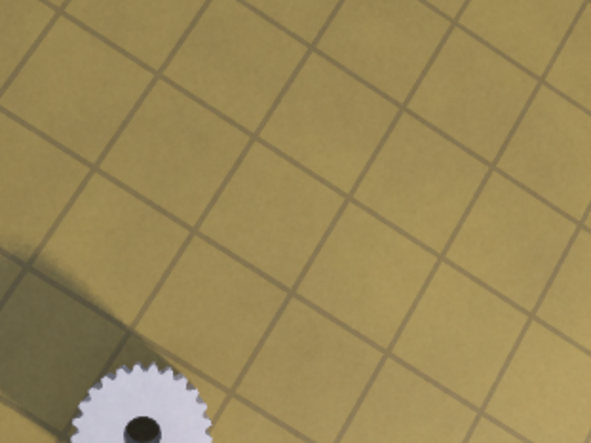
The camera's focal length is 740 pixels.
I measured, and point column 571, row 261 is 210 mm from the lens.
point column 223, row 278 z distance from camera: 191 mm
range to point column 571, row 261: 210 mm
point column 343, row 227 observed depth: 199 mm
